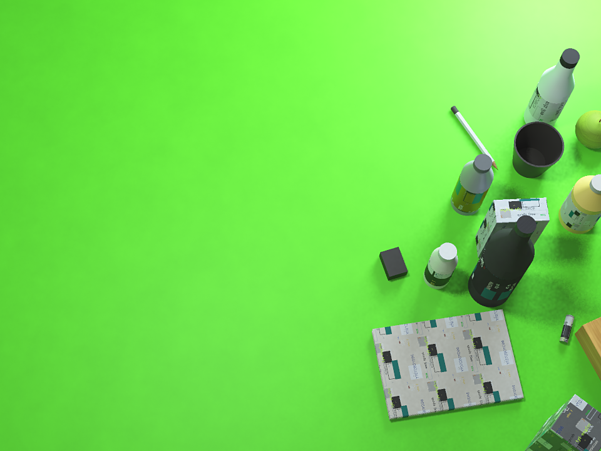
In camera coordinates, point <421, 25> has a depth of 7.6 feet.
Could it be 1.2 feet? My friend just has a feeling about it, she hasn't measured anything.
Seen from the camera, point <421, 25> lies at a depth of 7.6 feet.
